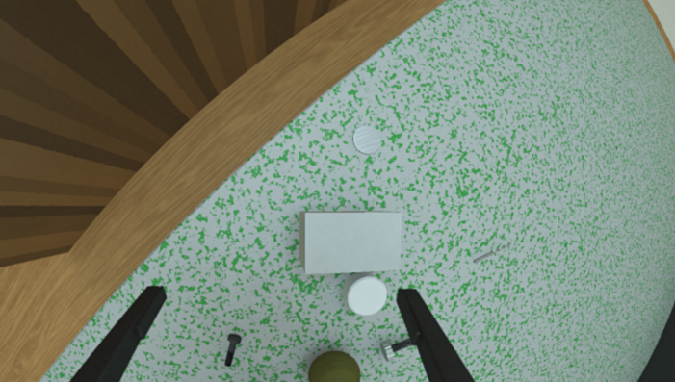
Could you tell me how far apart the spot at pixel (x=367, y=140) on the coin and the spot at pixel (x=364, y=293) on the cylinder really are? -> 12.3 cm.
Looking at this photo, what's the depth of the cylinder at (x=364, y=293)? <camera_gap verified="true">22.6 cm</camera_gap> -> 22.6 cm.
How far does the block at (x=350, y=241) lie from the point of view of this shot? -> 19.5 cm.
